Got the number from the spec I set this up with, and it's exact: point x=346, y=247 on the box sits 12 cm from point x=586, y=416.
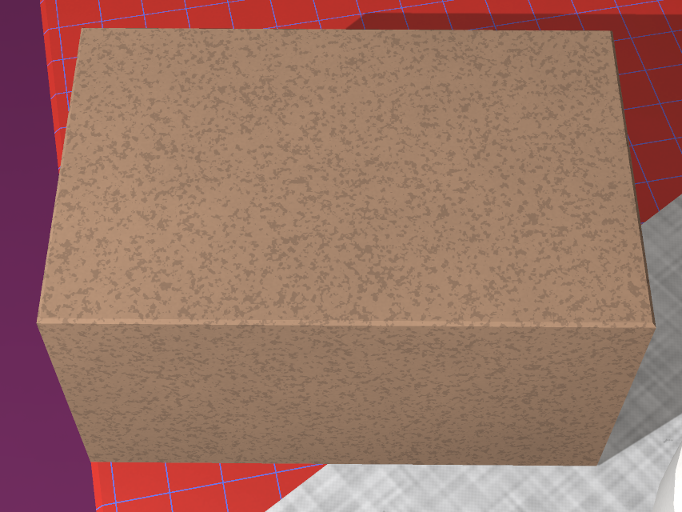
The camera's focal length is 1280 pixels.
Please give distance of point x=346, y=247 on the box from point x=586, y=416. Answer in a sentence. It comes to 12 cm.
